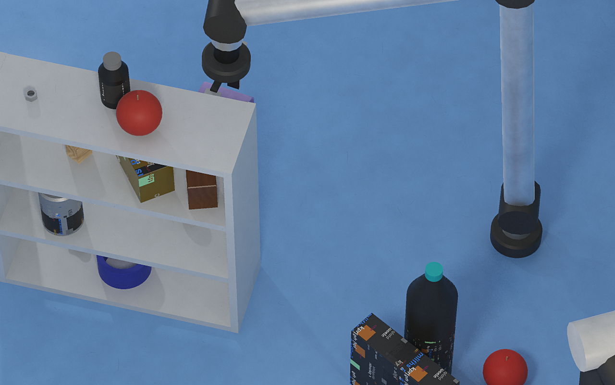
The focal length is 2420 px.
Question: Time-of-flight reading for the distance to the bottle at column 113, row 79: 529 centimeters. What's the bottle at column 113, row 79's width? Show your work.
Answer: Depth ≈ 529.0 cm (as stated)
Edges: (99, 81), (129, 78)
Apparent span = √((129 − 99)² + (81 − 78)²) = 30 px
Physical span = depth × apparent span ÷ focal length = 529.0 × 30 ÷ 2420 = 6.6 cm
